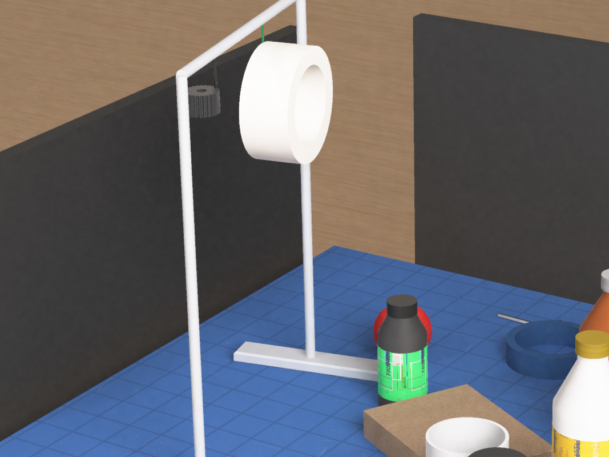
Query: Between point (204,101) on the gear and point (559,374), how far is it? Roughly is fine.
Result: 0.5 m
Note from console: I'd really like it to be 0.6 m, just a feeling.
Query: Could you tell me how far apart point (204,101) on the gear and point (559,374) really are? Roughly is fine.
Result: 0.5 m
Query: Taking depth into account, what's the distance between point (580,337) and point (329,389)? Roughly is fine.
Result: 0.4 m
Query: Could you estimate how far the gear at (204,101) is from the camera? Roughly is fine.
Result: 2 m
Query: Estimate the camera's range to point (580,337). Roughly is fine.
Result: 1.9 m
